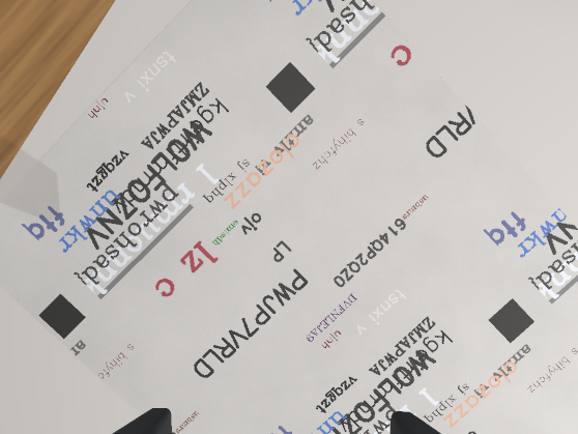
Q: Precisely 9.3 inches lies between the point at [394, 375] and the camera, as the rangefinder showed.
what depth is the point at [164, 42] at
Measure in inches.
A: 8.6 inches
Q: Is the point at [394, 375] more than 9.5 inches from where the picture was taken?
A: No
